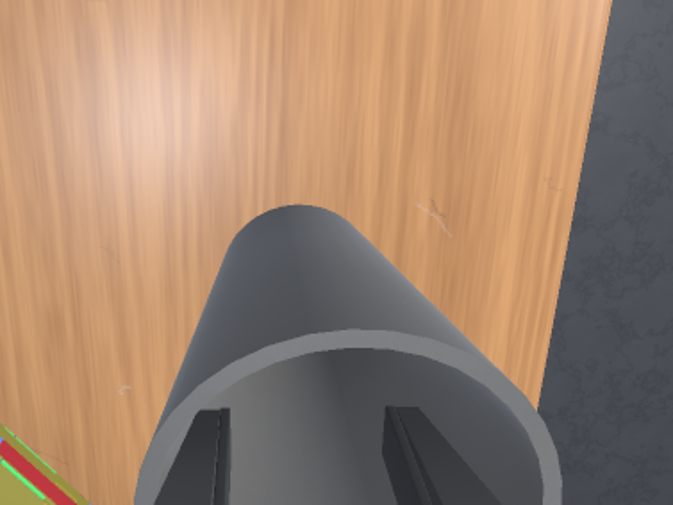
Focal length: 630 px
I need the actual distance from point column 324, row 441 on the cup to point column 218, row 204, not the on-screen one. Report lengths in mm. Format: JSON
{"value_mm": 77}

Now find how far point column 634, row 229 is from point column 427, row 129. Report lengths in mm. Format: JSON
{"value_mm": 1086}

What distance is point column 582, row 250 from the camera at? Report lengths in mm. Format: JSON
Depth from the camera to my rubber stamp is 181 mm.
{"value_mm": 1170}

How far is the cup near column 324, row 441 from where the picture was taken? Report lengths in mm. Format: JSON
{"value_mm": 167}

